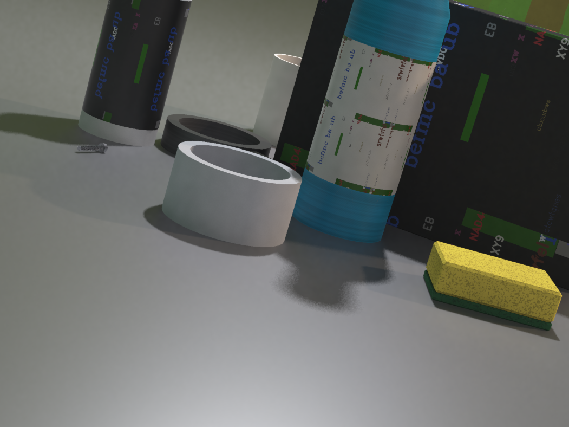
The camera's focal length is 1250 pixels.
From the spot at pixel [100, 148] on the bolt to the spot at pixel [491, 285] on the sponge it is 34.7 cm.
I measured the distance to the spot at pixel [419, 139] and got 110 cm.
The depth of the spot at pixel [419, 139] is 110 cm.
